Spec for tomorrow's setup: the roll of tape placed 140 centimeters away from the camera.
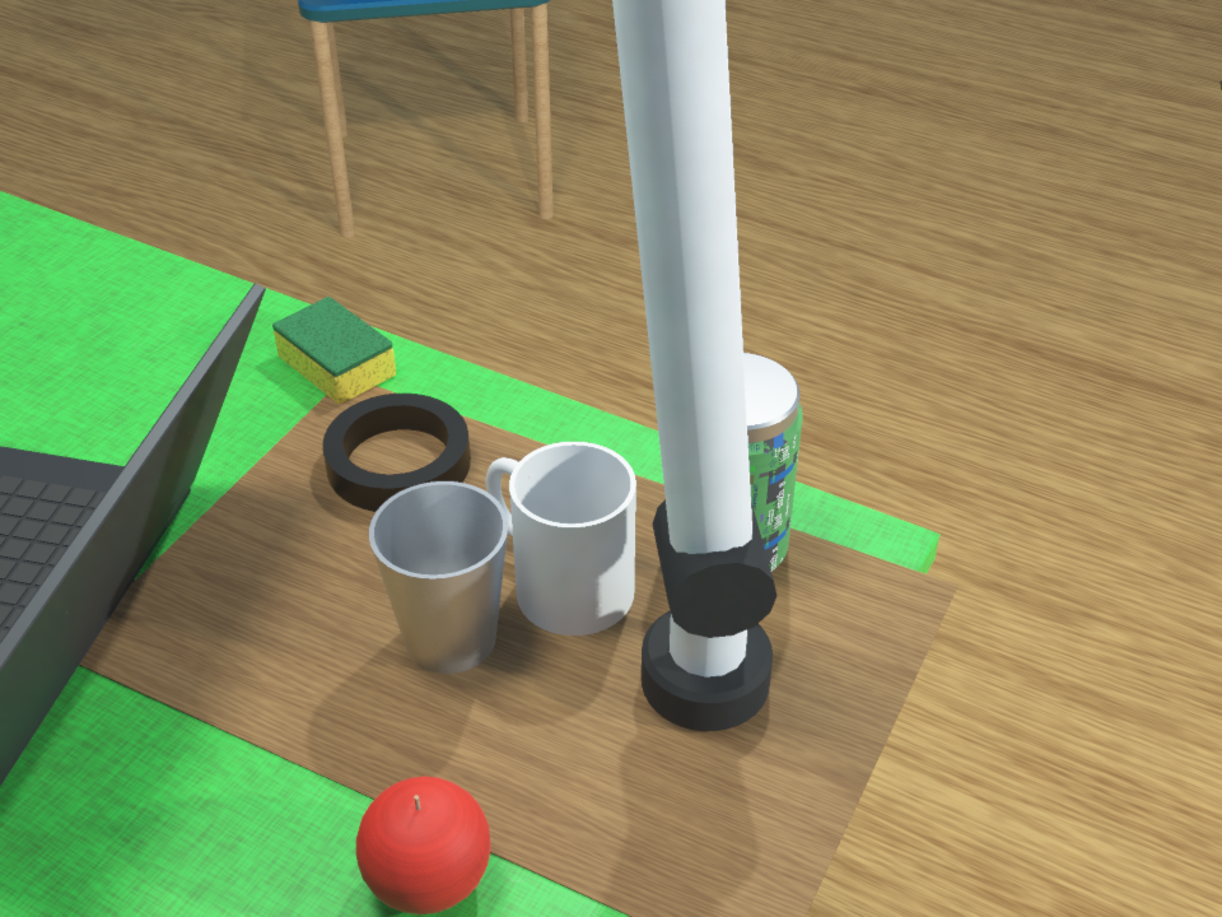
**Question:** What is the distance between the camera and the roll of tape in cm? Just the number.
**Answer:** 110.7

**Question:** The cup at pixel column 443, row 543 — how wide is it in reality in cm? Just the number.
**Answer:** 7.1

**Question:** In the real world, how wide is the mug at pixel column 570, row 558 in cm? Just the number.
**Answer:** 7.9

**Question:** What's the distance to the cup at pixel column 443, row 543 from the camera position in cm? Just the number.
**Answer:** 94.9

